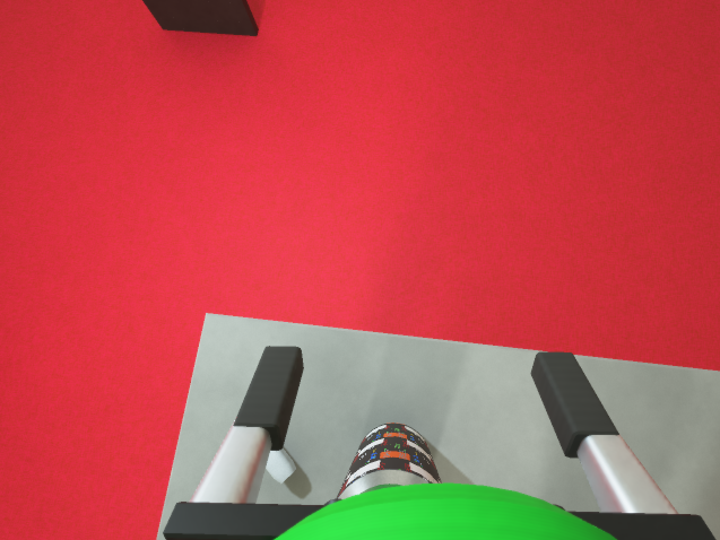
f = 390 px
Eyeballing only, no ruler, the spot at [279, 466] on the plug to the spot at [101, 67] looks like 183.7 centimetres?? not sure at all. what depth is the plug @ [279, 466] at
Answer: ~26.9 centimetres
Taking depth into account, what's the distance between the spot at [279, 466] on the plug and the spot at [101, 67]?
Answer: ~176.9 centimetres
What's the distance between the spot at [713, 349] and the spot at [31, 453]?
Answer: ~201.8 centimetres
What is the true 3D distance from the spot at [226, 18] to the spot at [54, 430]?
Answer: ~145.2 centimetres
